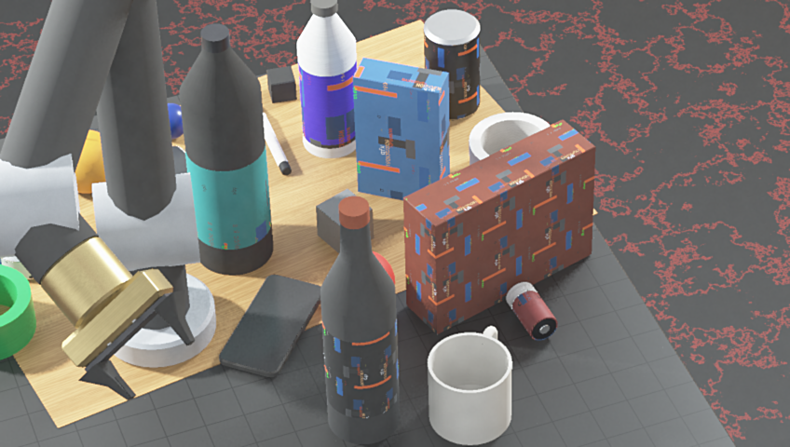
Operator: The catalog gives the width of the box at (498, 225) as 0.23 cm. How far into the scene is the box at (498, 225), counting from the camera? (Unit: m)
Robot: Around 2.72 meters
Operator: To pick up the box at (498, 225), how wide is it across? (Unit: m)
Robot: Roughly 0.23 meters. The 0.23 cm figure must have the wrong number or unit.
